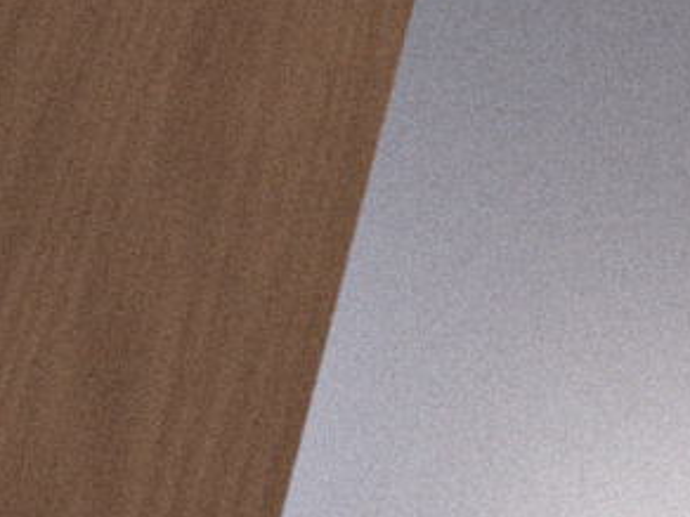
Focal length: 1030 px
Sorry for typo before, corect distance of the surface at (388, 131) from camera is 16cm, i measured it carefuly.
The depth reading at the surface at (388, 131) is 16cm.
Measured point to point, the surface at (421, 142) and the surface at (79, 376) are 6cm apart.
